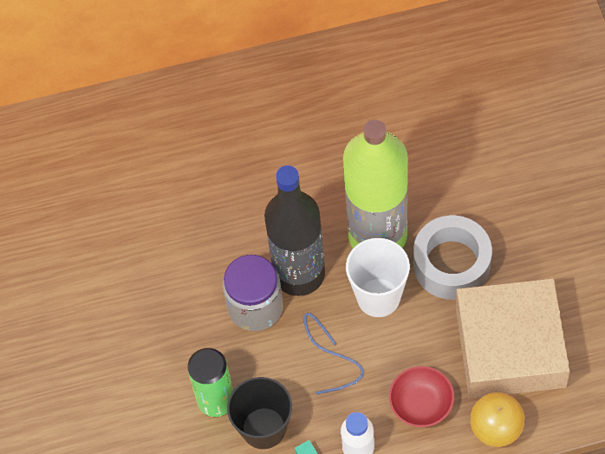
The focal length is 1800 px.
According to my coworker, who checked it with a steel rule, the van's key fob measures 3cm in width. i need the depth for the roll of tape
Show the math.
True size ≈ 11.1 cm
Edge pixels: (413, 257), (491, 257)
Size in the image = 491 − 413 = 78 px
Distance = focal length × true size ÷ size in the image = 1800 × 11.1 ÷ 78 = 256.2 cm
